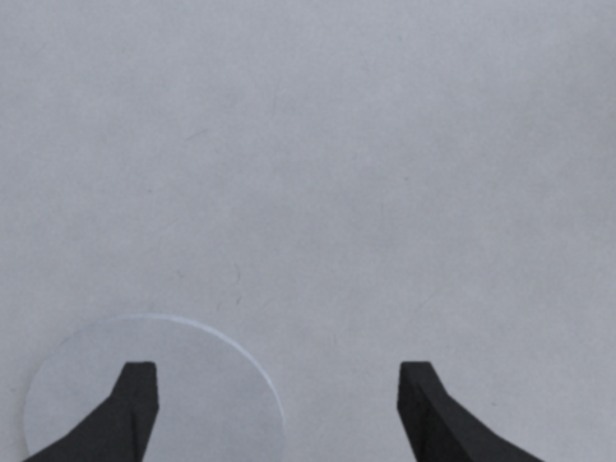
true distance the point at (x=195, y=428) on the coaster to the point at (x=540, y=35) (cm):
19
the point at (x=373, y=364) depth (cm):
21
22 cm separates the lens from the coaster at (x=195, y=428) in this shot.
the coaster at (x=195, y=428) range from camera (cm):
22
